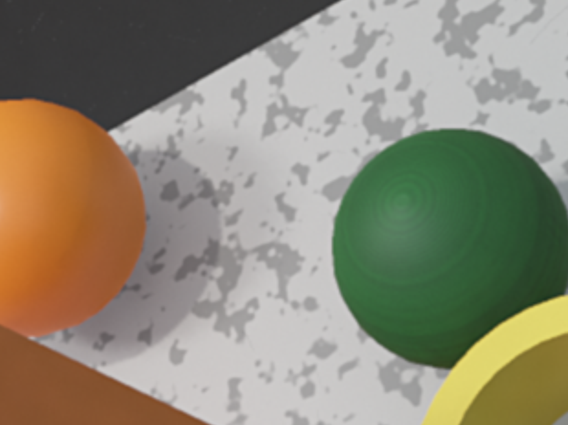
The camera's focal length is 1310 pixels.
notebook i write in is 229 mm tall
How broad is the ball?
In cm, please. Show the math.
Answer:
Depth: about 34.6 cm
Opposite edges: (347, 304), (546, 174)
Size in the image = sqrt((546 - 347)^2 + (304 - 174)^2) = 238 px
Actual size = depth * size in the image / focal length = 34.6 * 238 / 1310 = 6.3 cm
